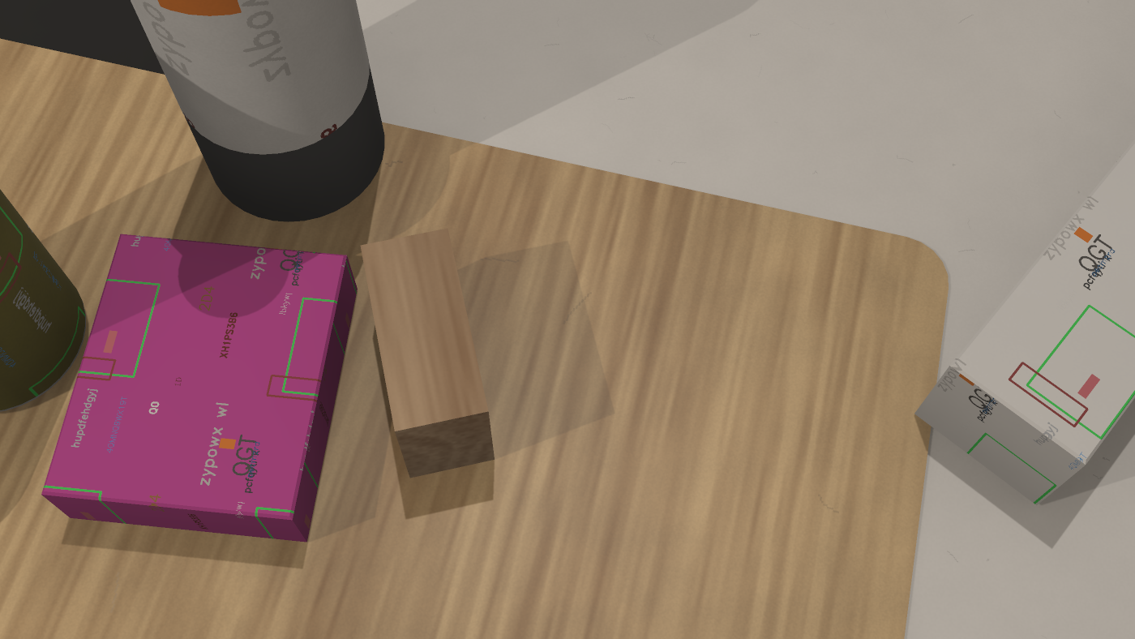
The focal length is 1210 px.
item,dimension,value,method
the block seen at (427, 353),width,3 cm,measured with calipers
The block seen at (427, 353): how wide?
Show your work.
Real span ≈ 3.0 cm (as stated)
Answer: 3.0 cm
